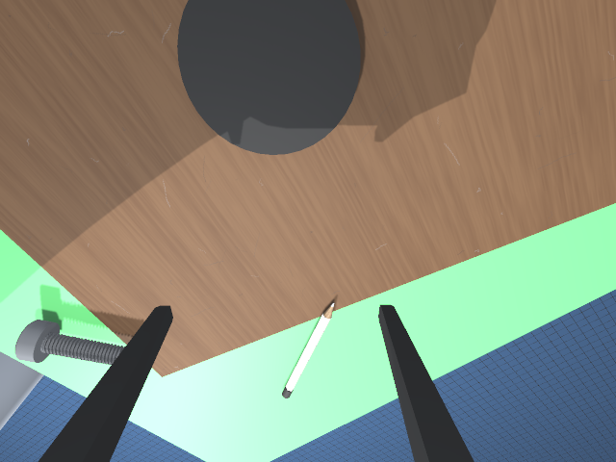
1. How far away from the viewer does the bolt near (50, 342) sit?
approx. 0.262 m
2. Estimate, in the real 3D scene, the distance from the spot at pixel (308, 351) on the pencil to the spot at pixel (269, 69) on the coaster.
approx. 0.209 m
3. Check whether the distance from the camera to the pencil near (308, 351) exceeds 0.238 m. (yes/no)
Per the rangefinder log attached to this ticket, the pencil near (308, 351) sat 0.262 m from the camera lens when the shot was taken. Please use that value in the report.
yes
